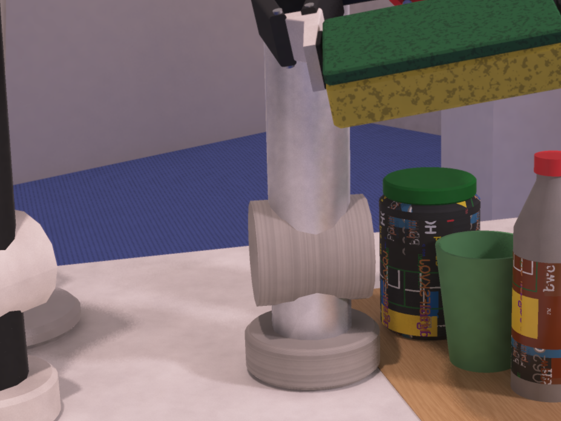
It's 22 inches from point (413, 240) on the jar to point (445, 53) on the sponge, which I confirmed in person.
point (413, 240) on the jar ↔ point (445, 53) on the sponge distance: 22 inches.
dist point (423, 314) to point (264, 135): 152 inches.
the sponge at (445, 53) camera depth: 19 inches.
